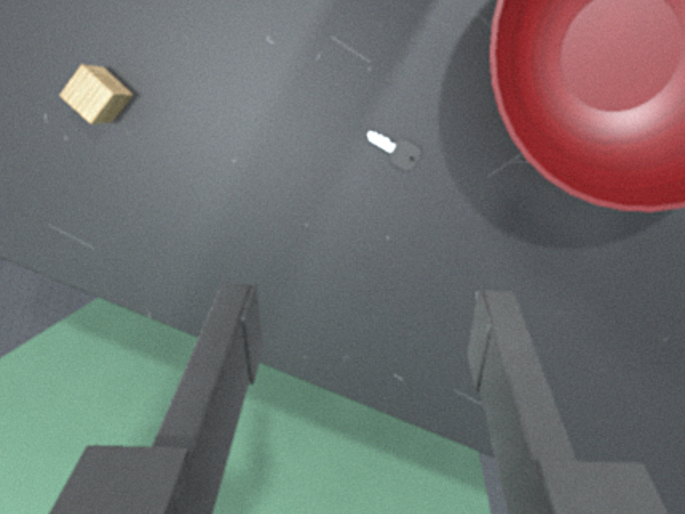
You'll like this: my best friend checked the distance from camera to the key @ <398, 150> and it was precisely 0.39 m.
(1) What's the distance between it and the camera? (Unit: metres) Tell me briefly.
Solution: 0.39 m from the camera.
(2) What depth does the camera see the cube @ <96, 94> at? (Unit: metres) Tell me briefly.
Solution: It's 0.38 m away.
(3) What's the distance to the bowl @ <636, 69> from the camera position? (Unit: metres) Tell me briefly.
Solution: The camera is 0.35 m from the bowl @ <636, 69>.
